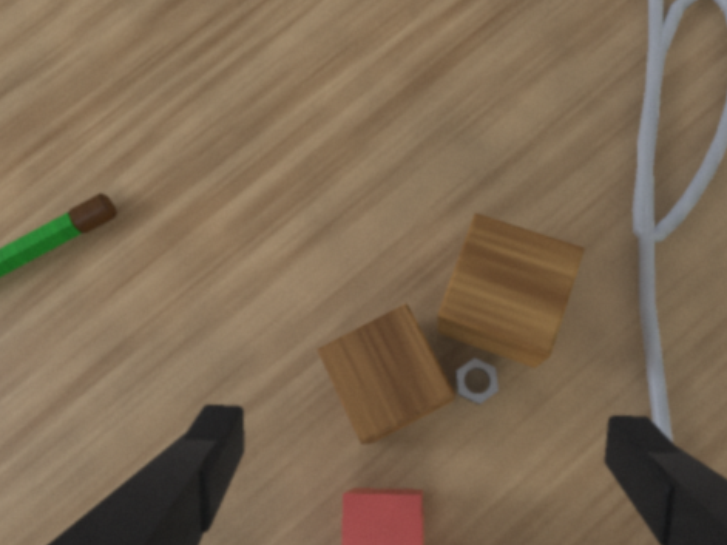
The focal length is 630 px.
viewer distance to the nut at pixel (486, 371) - 21 cm.
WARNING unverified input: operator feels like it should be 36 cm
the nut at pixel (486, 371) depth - 21 cm.
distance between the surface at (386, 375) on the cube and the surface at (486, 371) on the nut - 4 cm.
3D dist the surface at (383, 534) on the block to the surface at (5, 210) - 19 cm.
